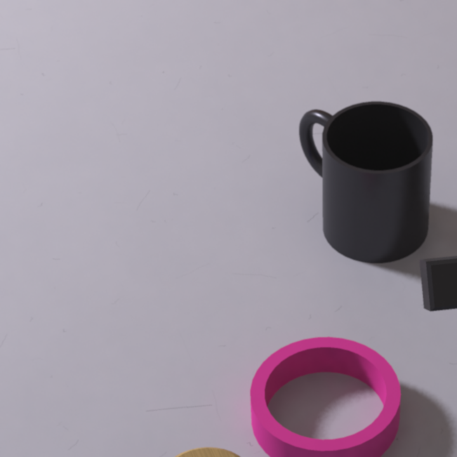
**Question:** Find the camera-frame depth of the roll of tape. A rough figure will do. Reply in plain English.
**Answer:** Roughly 114 centimetres from the viewpoint.

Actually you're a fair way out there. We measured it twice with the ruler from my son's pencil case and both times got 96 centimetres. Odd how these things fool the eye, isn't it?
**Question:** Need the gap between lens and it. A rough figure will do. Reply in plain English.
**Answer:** 96 centimetres, going by the figure you gave.

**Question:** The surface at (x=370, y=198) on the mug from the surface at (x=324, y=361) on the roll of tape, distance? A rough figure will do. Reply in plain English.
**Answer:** I get 10 centimetres.

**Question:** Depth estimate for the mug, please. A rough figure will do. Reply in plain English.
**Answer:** Depth: 99 centimetres.

